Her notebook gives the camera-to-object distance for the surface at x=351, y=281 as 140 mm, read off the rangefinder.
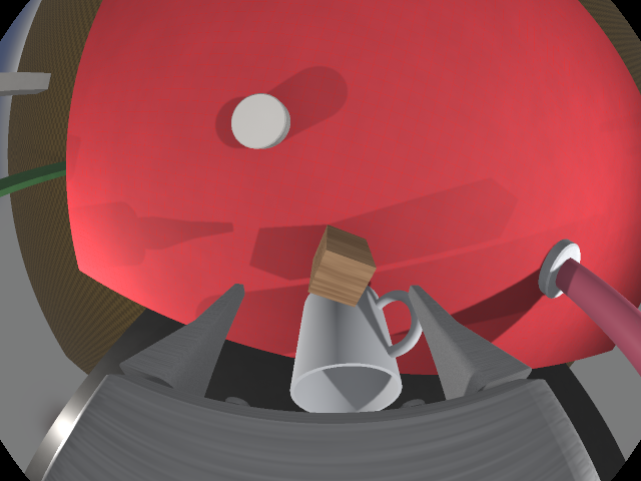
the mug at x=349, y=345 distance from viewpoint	124 mm
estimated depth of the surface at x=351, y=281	140 mm
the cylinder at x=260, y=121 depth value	134 mm
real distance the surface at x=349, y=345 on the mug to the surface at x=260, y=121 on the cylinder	147 mm
